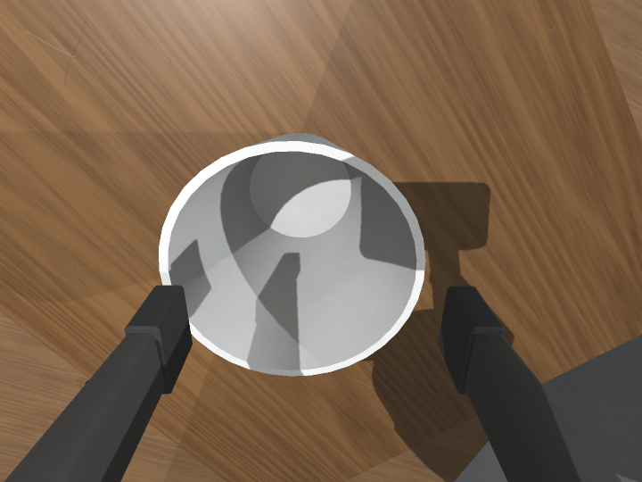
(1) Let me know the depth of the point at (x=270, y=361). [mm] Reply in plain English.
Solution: Looks like 152 mm.
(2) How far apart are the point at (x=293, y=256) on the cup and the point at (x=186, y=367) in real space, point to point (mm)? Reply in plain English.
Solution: 130 mm
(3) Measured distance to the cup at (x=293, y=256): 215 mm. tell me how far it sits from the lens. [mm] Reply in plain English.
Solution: 215 mm.
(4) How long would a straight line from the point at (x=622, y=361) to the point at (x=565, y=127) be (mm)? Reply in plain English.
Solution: It comes to 477 mm.
